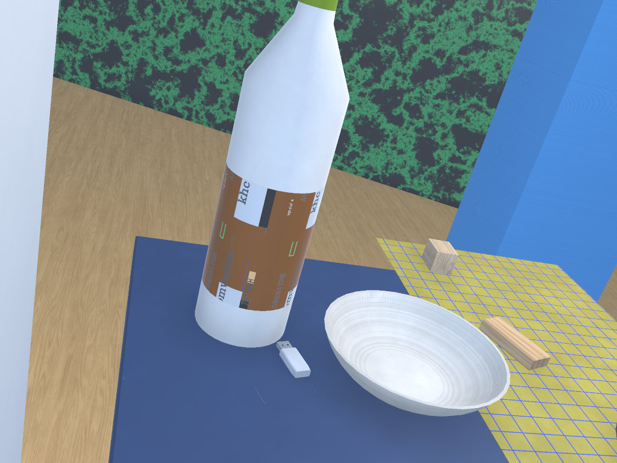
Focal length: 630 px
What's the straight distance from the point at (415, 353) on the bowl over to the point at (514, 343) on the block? I'd say 12.3 cm.
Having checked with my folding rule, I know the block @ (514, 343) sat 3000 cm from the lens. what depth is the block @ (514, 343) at It looks closer to 67.1 cm, so I'd double-check that 3000 cm.
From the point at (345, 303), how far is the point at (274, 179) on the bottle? They're about 16.9 cm apart.
